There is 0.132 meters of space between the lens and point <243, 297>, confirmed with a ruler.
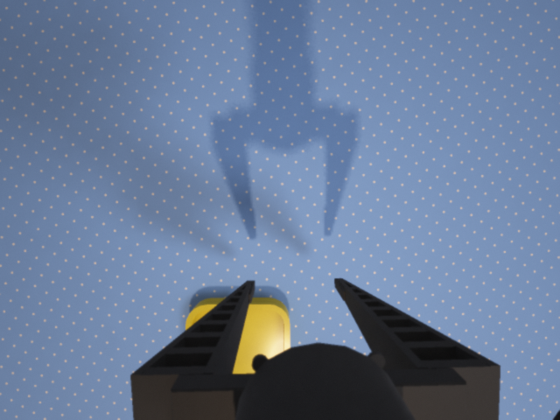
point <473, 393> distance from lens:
0.069 meters
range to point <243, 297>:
0.132 meters
